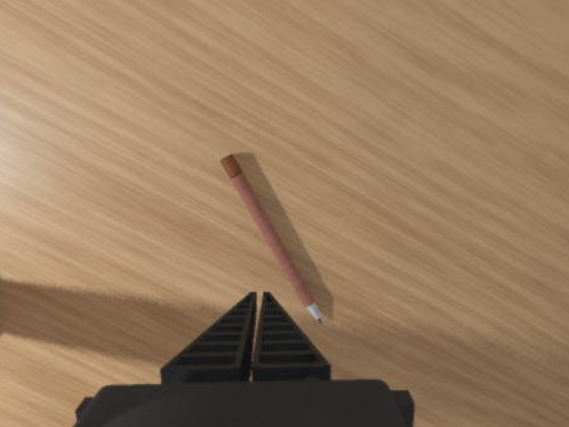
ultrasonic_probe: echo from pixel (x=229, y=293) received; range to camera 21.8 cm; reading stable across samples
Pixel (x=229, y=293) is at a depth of 21.8 cm.
